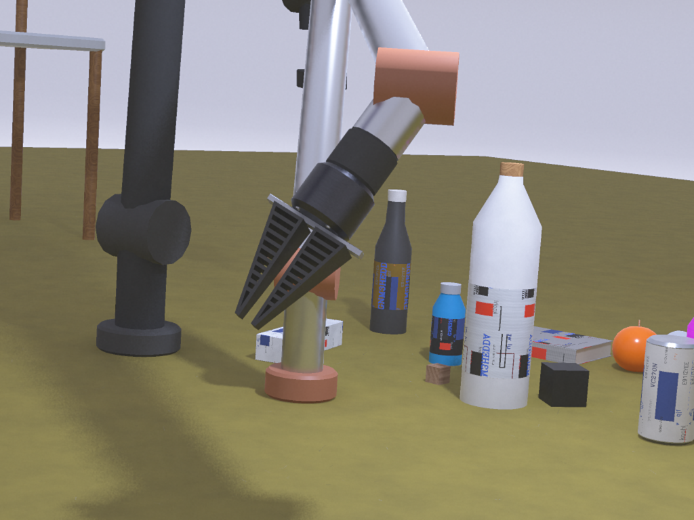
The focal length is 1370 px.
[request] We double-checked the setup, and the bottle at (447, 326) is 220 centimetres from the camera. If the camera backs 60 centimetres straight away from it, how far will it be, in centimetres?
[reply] 280 centimetres
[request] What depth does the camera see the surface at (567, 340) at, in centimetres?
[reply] 235 centimetres
